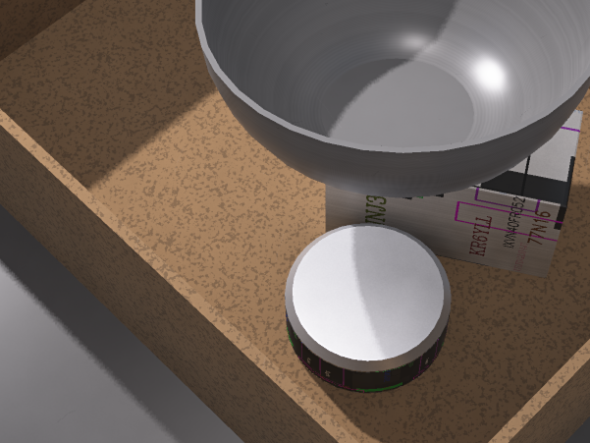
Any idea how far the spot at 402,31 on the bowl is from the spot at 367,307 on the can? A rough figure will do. A string stretched from the spot at 402,31 on the bowl to the spot at 367,307 on the can would measure 0.15m.
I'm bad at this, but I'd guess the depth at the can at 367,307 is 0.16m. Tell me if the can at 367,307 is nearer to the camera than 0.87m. Yes
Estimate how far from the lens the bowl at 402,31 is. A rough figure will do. Seen from the camera, the bowl at 402,31 lies at a depth of 0.7m.
